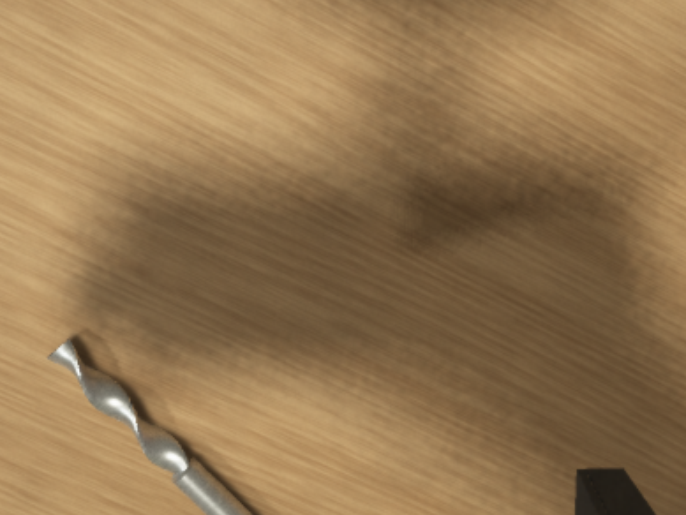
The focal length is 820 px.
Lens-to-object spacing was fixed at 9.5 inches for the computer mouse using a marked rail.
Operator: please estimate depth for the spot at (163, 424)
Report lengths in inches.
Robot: 10.1 inches
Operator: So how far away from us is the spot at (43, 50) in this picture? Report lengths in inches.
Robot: 8.8 inches
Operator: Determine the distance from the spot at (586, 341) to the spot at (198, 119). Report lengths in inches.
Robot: 5.2 inches
